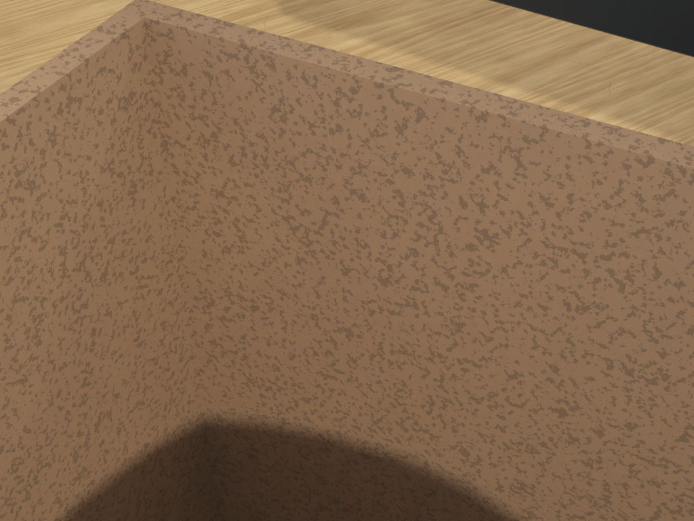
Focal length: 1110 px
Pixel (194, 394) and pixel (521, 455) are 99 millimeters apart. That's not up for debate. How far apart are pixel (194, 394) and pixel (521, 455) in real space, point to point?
99 millimeters.
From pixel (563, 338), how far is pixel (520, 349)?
12 millimeters.
